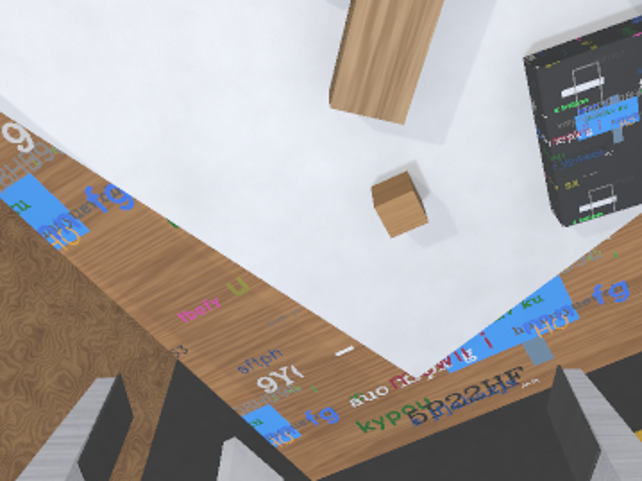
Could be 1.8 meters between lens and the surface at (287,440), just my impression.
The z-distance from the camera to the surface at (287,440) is 0.485 meters.
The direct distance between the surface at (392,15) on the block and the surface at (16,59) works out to 0.201 meters.
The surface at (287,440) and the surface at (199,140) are 0.286 meters apart.
